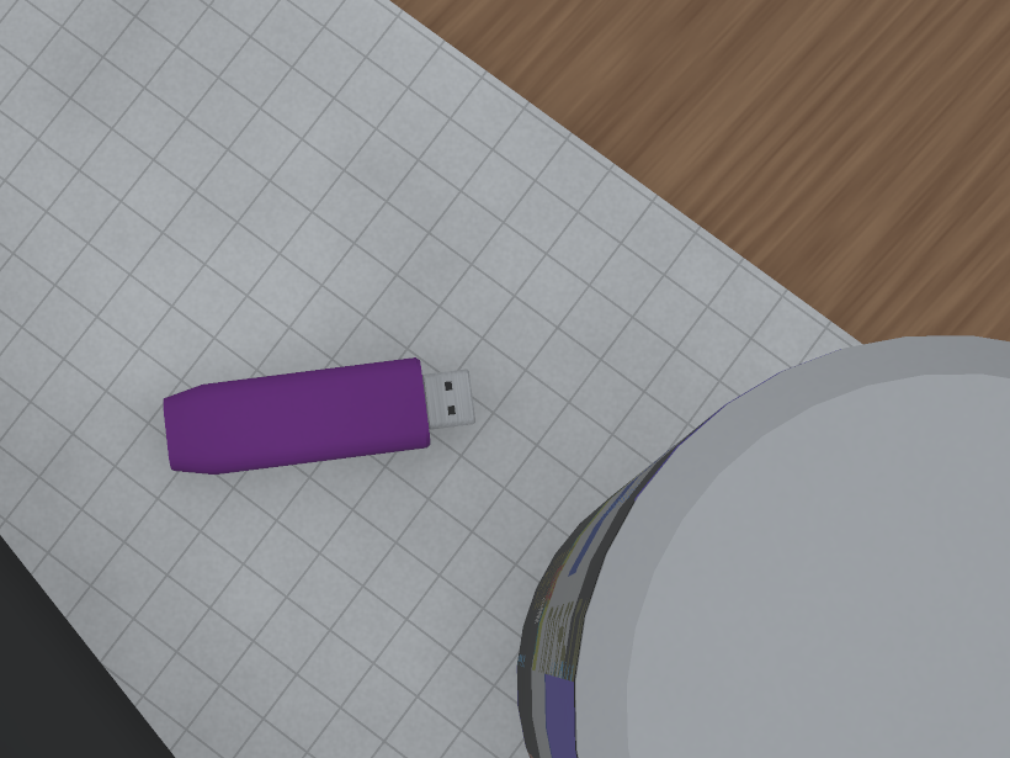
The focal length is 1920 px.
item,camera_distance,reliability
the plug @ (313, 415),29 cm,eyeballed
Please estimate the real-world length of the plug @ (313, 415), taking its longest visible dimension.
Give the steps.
Depth ≈ 28.2 cm
Edges: (167, 434), (472, 396)
Size in pixels = √((472 − 167)² + (434 − 396)²) = 307 px
True size = depth × size in pixels / focal length = 28.2 × 307 / 1920 = 4.5 cm
